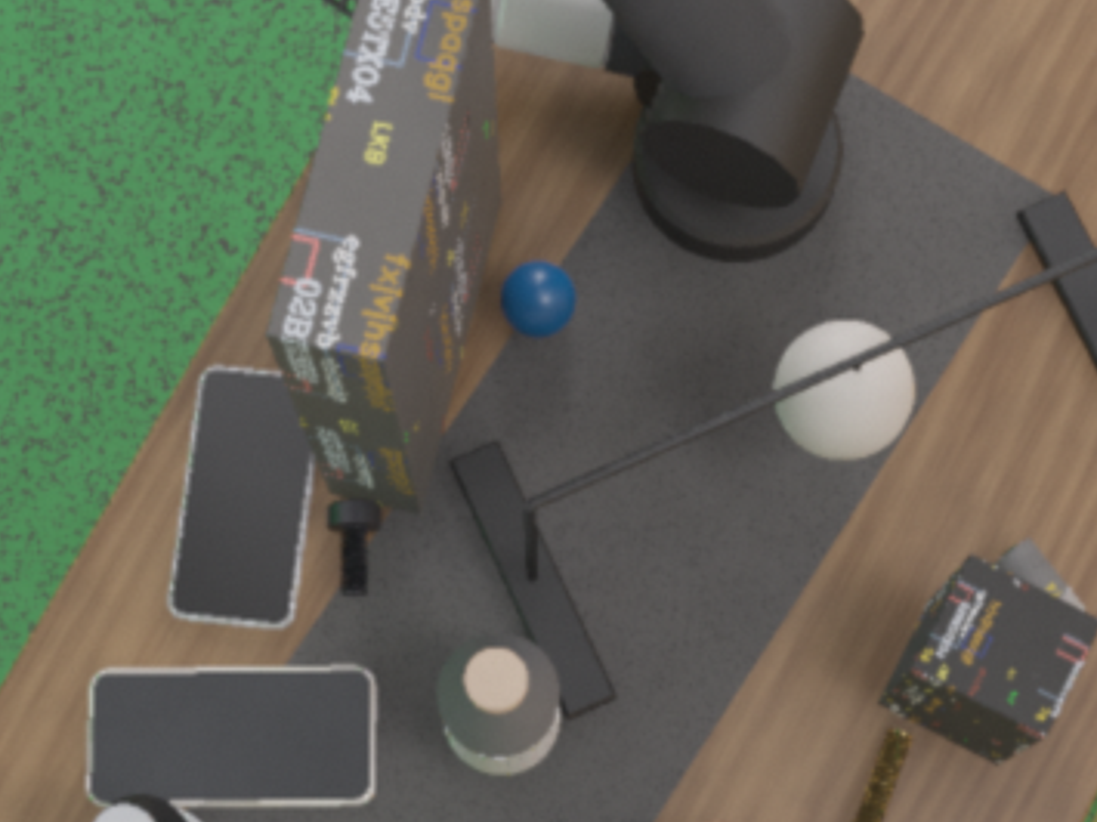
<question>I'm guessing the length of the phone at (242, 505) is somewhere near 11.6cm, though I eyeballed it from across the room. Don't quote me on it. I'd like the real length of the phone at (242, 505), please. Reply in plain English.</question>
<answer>I make the phone at (242, 505) about 14.4cm.</answer>
